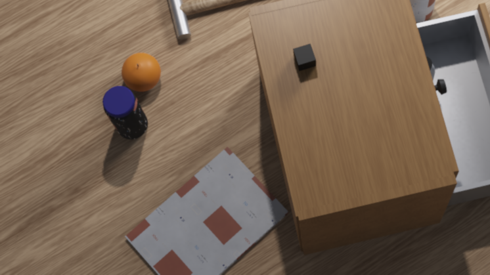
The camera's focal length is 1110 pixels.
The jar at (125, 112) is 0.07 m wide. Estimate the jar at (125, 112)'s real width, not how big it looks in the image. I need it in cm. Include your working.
Real span = 7.0 cm (your figure)
There's nothing to calculate: the width is 7.0 cm.
